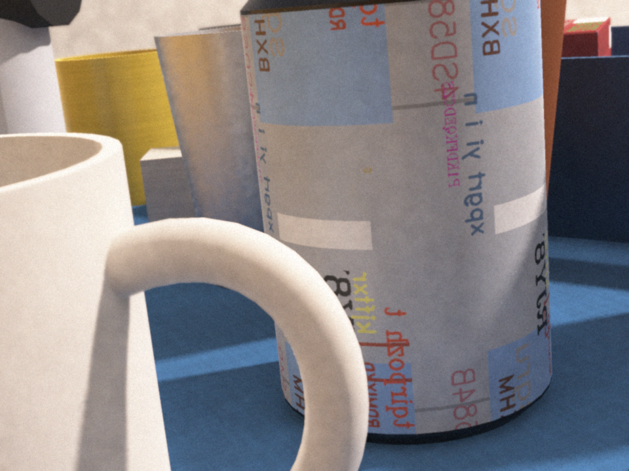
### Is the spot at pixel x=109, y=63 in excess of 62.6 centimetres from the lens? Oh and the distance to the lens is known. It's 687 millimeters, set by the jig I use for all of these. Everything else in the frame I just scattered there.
Yes.

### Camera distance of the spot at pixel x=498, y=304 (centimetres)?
About 28.8 centimetres.

